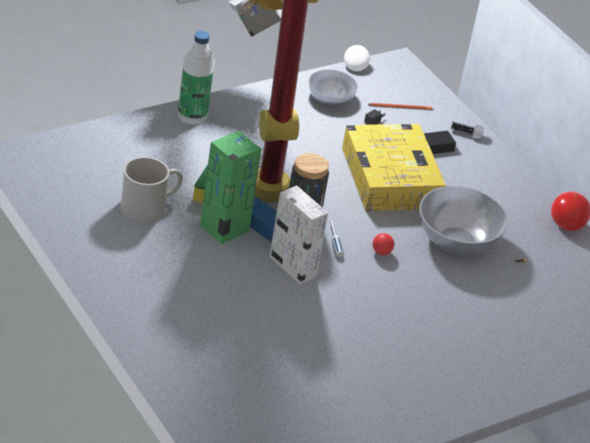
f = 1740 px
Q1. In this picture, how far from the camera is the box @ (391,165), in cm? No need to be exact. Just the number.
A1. 349

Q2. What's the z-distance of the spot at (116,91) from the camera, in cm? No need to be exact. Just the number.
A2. 509

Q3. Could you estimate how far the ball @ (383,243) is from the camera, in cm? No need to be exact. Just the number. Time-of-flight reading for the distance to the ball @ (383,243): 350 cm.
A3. 350

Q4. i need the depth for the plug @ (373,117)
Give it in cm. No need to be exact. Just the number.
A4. 385

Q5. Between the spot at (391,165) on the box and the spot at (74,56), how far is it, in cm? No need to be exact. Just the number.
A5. 204

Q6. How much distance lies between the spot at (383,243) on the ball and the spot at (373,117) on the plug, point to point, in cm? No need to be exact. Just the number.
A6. 45

